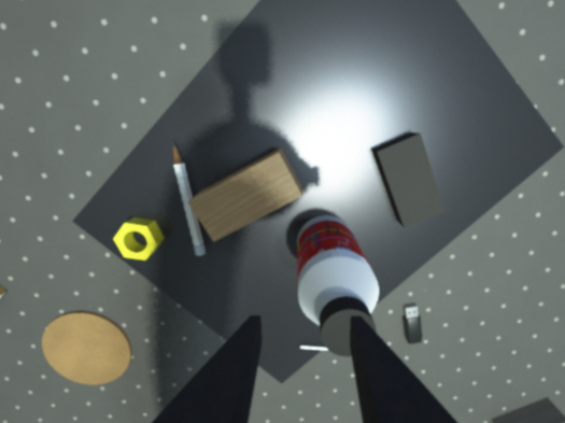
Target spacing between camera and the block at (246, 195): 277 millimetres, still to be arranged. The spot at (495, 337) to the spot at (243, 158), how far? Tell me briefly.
316 millimetres
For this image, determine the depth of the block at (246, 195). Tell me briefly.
244 millimetres or so.
